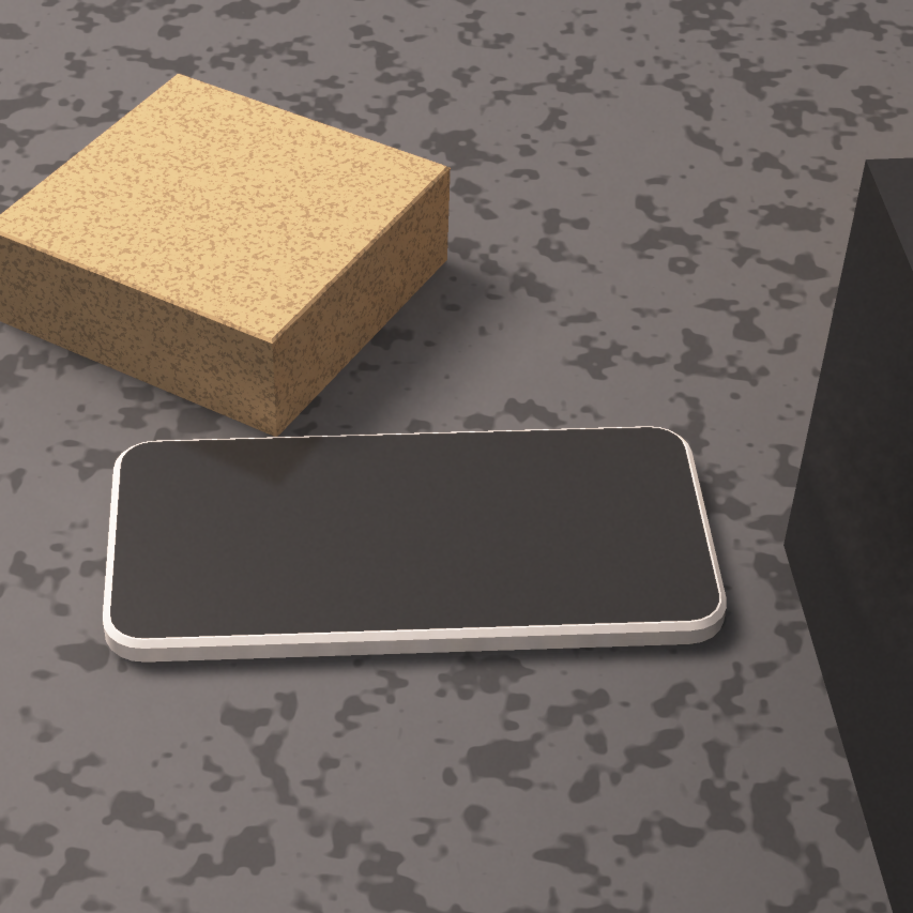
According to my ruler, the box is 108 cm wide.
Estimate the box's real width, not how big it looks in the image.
Roughly 108 mm. The 108 cm figure must have the wrong number or unit.

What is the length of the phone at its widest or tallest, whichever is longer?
155 mm

